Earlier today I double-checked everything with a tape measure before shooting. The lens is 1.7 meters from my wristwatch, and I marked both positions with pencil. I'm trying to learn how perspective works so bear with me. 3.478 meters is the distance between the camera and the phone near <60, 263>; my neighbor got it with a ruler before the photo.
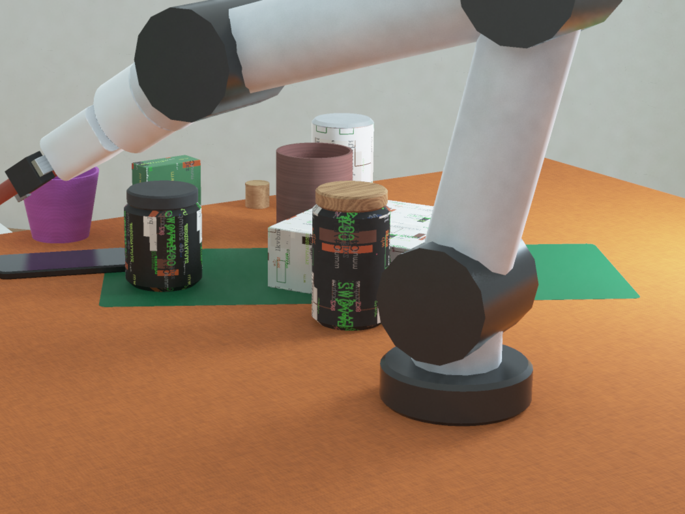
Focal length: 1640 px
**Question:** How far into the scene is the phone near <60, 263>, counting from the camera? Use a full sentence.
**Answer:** Relative to the camera, the phone near <60, 263> sits at a depth of 3.478 meters.

